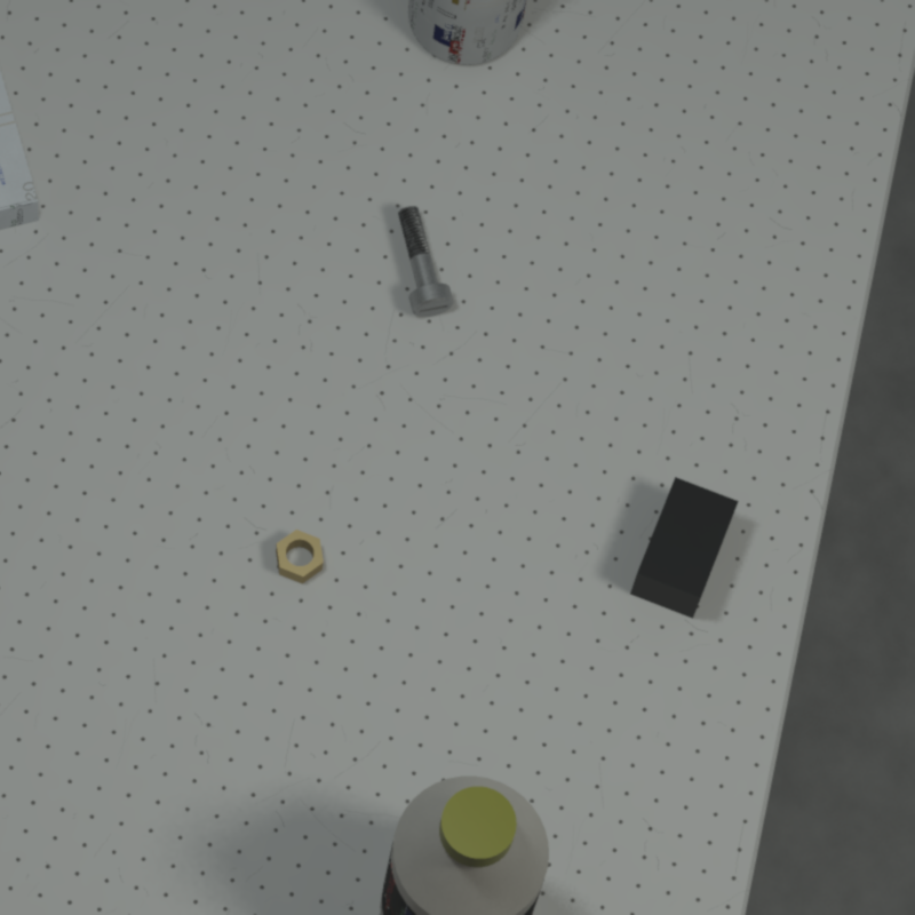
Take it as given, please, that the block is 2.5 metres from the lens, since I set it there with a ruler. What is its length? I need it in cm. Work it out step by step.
Distance from the camera = 250.0 cm (as stated)
Opposite edges: (661, 605), (706, 489)
Apparent span = √((706 − 661)² + (605 − 489)²) = 124 px
Focal length ≈ 4310 px
Physical span = distance from the camera × apparent span / focal length = 250.0 × 124 / 4310 = 7.2 cm
